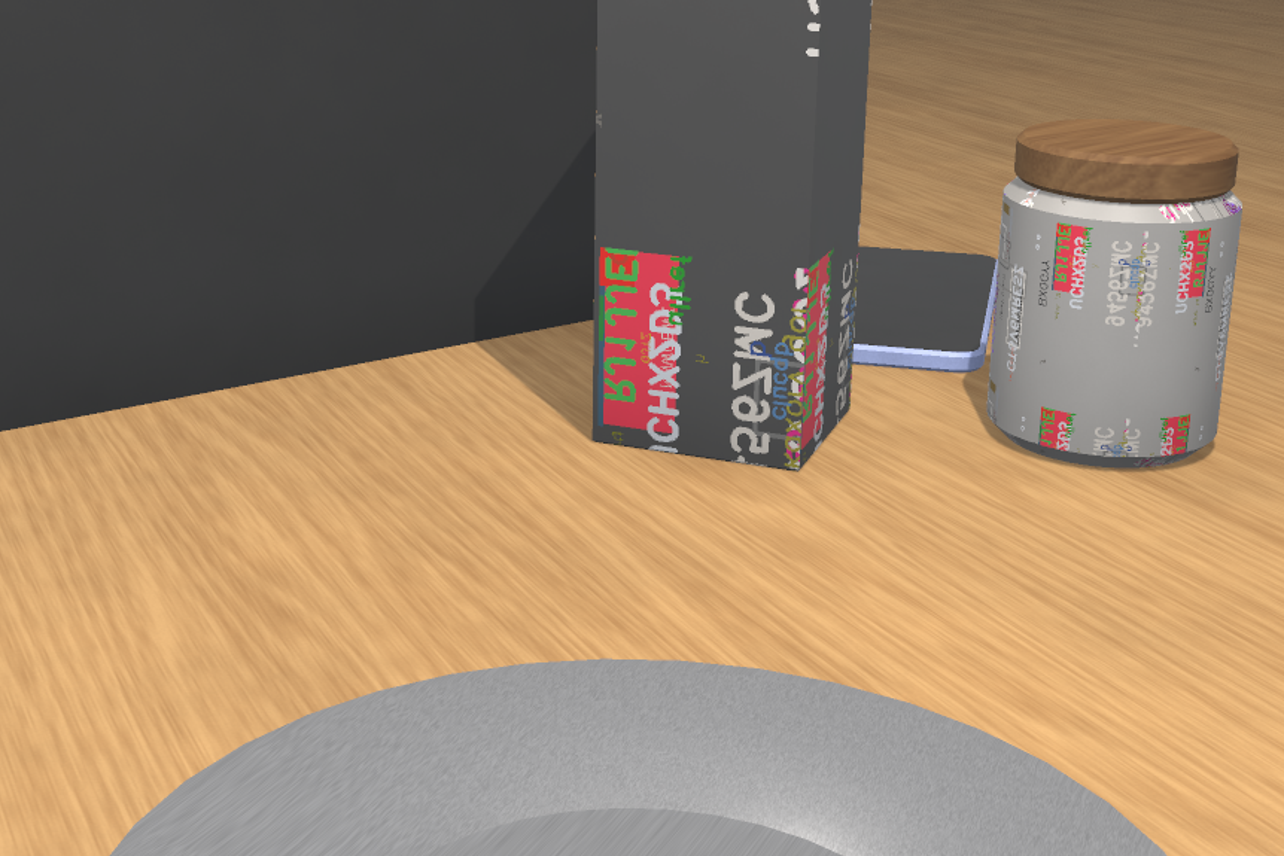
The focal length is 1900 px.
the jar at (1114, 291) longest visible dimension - 11.5 centimetres
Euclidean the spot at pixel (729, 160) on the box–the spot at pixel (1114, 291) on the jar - 12.9 centimetres
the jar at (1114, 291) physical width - 7.3 centimetres
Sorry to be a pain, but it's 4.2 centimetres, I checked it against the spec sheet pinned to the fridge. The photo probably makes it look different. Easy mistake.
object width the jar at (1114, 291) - 4.2 centimetres
